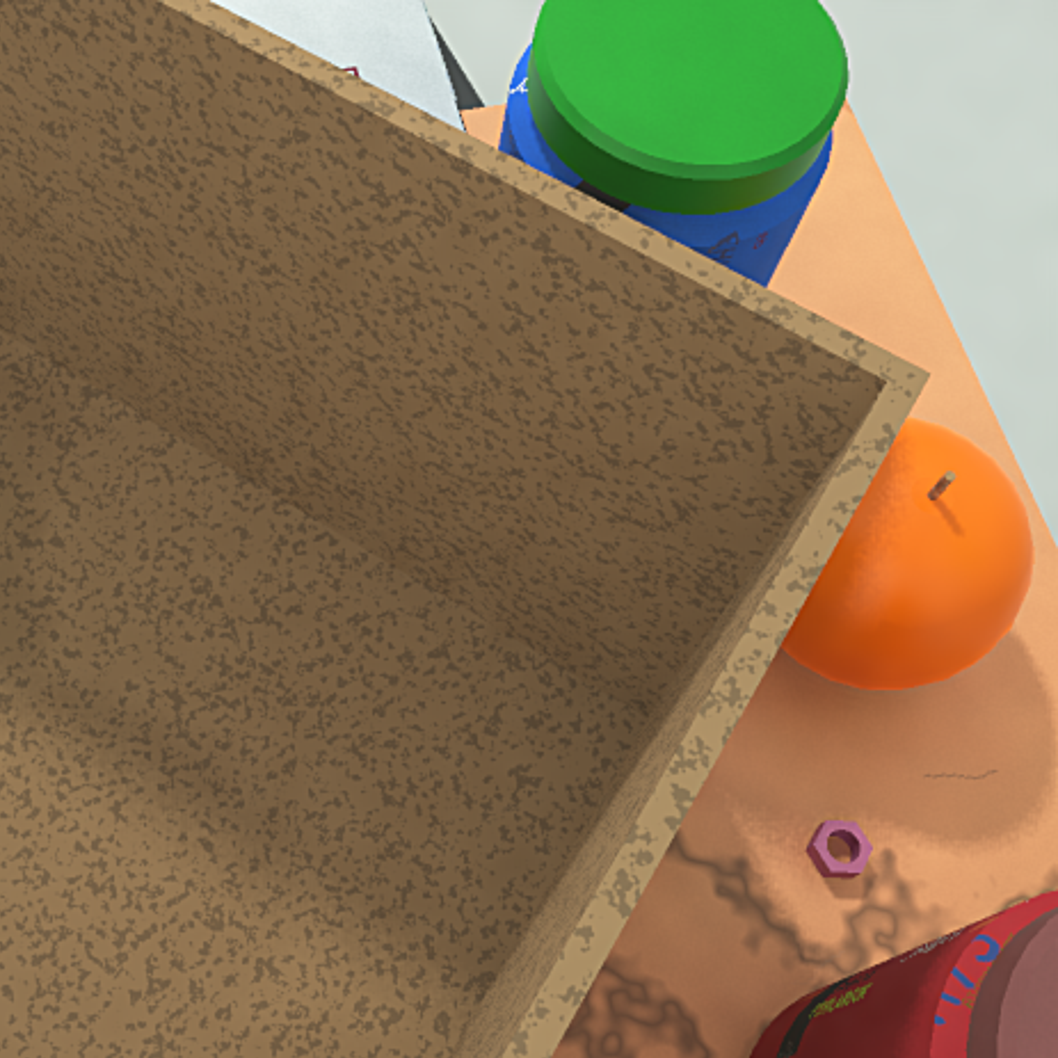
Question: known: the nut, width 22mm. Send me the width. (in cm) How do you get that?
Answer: Real size = 2.2 cm (from the question)
So the width is 2.2 cm.
